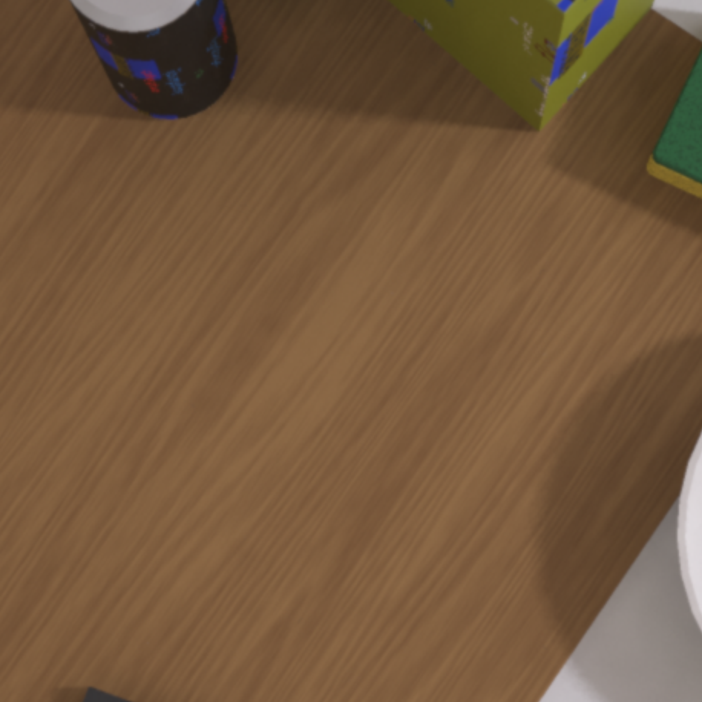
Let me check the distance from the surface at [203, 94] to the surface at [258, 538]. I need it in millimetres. Somewhere around 174 mm.
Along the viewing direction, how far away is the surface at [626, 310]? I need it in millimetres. It's about 933 mm away.
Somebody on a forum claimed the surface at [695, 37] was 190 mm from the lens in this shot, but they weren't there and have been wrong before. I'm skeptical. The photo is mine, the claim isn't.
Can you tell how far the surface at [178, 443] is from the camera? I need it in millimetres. I'd estimate 930 mm.
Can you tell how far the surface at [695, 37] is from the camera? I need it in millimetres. 948 mm.
